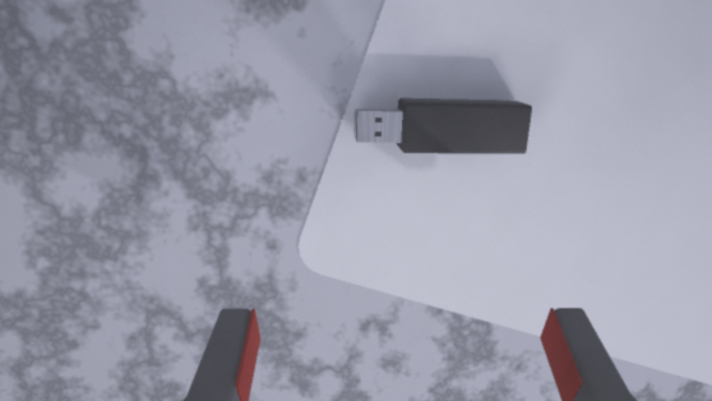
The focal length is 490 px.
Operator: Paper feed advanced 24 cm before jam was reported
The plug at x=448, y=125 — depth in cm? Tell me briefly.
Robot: About 12 cm from the camera.
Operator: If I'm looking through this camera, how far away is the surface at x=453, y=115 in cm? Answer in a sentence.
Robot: I'd estimate 12 cm.
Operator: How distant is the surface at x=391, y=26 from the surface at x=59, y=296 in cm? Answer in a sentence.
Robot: The distance is about 12 cm.
